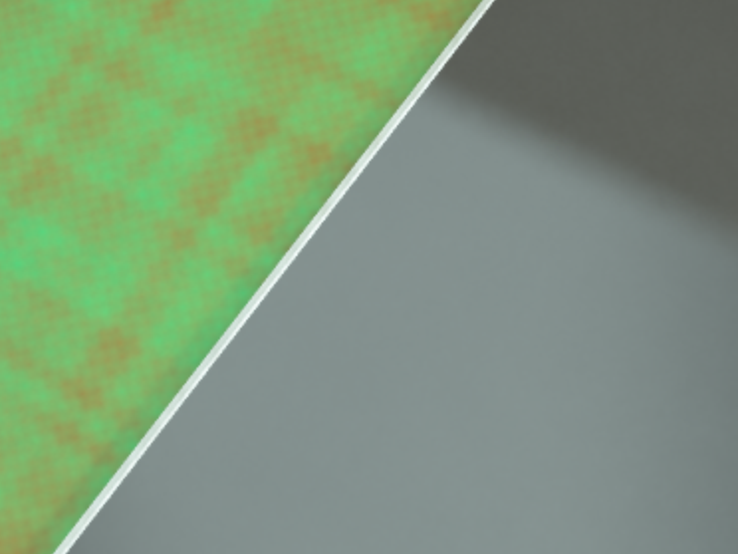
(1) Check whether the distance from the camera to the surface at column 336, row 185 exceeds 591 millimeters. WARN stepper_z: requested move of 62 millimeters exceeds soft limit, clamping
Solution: No
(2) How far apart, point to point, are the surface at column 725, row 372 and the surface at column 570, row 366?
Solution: Approx. 19 millimeters
